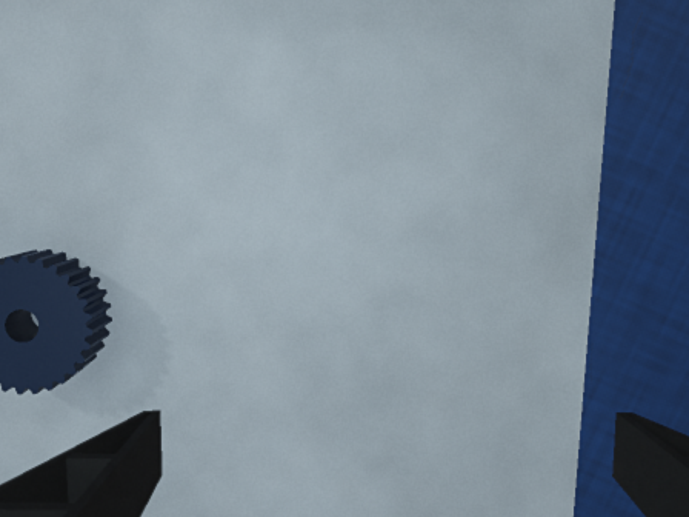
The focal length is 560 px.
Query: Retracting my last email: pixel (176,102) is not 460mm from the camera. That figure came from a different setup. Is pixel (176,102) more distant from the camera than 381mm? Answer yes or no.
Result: No.
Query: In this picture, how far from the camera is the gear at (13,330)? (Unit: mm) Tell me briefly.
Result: That's 190mm.
